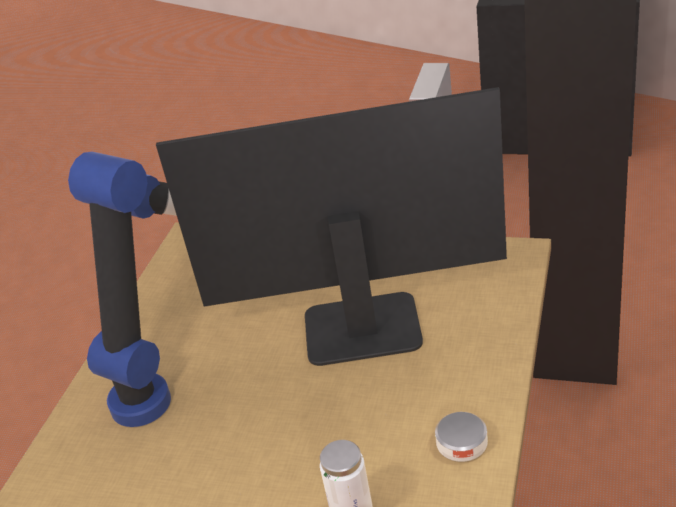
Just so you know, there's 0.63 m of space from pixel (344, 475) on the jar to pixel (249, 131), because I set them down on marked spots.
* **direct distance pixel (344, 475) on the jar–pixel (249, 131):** 0.63 m
